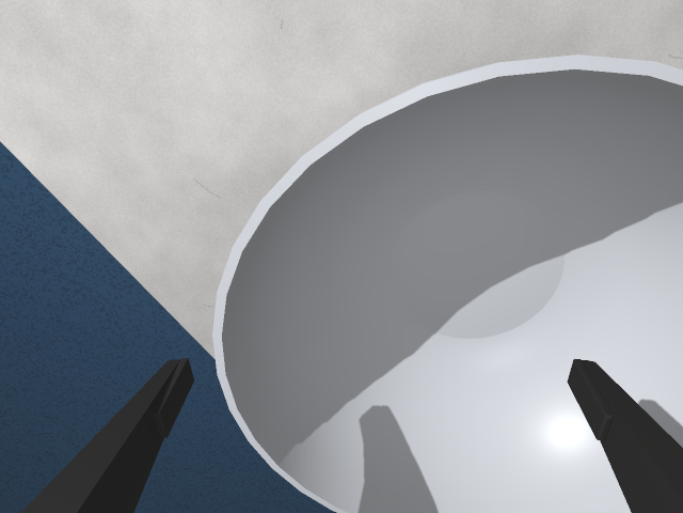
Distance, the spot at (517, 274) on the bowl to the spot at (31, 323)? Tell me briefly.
Roughly 161.6cm in a straight line.
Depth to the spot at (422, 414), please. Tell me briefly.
The spot at (422, 414) sits about 22.5cm away.
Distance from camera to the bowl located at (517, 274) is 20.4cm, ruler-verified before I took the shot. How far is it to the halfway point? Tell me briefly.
That comes to 10.2cm.
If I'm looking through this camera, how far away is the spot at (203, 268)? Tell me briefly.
The depth is 22.3cm.
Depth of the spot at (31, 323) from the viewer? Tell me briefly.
It's 143.1cm away.
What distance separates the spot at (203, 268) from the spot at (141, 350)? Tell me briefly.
137.8cm
